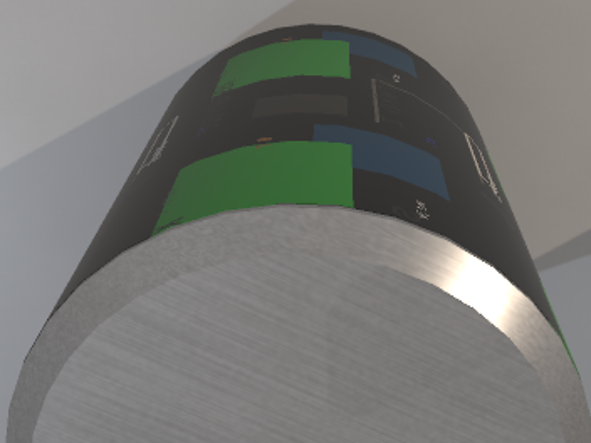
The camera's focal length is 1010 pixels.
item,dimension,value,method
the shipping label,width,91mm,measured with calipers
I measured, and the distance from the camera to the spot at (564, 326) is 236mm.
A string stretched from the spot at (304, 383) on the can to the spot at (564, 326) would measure 134mm.
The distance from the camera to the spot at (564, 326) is 236mm.
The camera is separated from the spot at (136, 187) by 146mm.
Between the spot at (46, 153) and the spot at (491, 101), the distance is 97mm.
